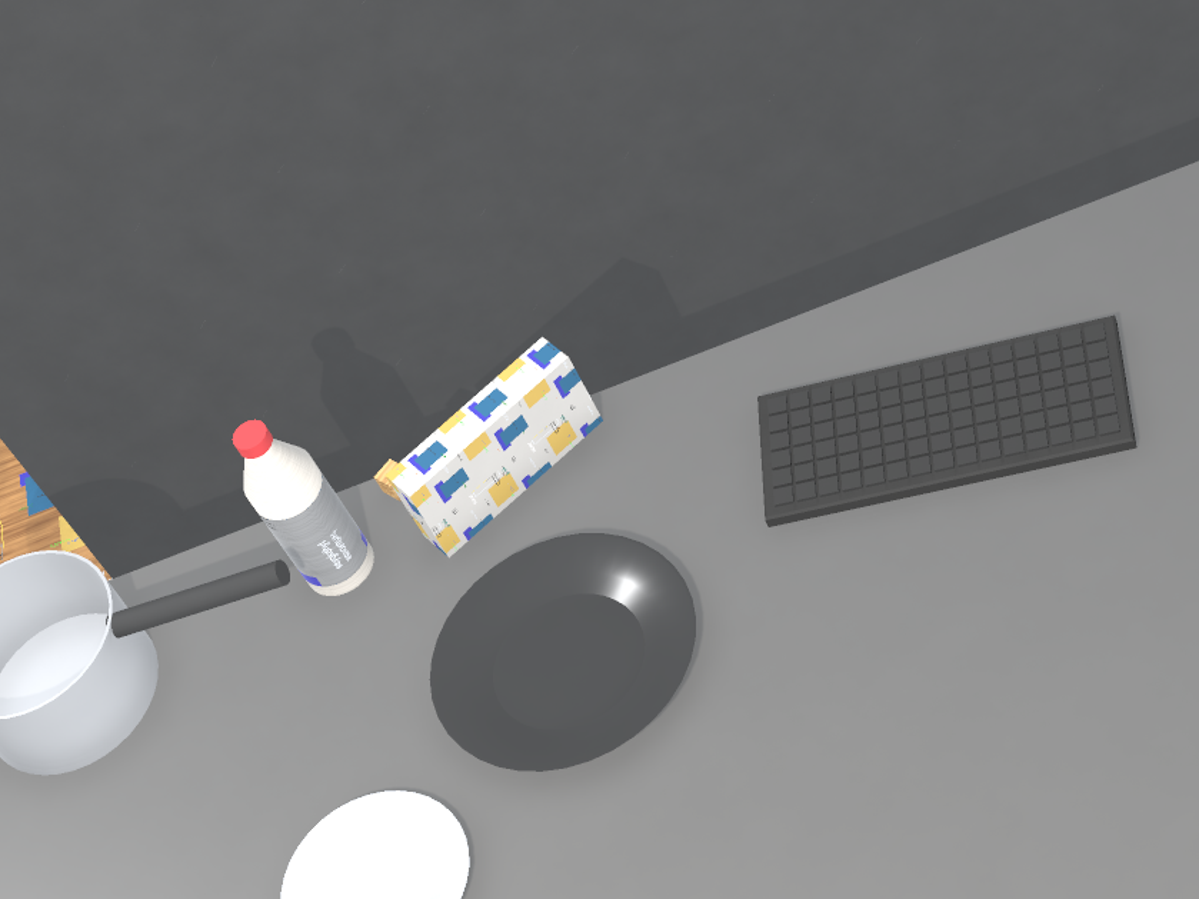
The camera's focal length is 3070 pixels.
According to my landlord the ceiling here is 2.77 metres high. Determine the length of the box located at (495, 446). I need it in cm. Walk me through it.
Depth: about 256.6 cm
Edge pixels: (413, 519), (577, 374)
Size in pixels = sqrt((577 - 413)^2 + (519 - 374)^2) = 219 px
Physical size = depth * size in pixels / focal length = 256.6 * 219 / 3070 = 18.3 cm
